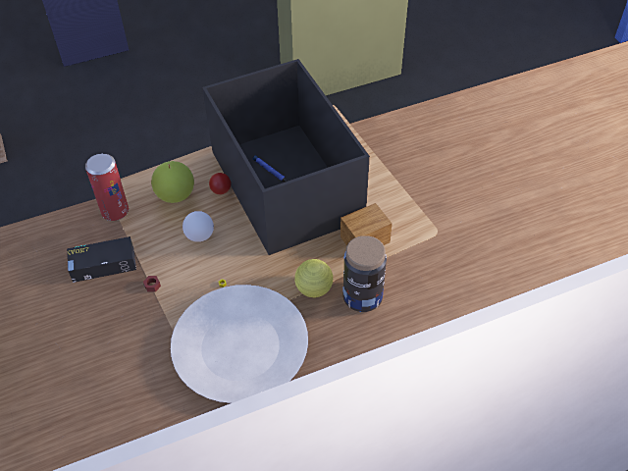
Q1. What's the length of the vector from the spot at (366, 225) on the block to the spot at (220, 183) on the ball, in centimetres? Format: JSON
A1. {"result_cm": 30}

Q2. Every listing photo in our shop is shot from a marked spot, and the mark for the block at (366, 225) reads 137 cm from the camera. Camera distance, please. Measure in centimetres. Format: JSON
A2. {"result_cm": 137}

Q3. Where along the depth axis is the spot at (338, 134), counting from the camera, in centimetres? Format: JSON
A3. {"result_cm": 141}

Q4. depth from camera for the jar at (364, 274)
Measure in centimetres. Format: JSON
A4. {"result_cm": 123}

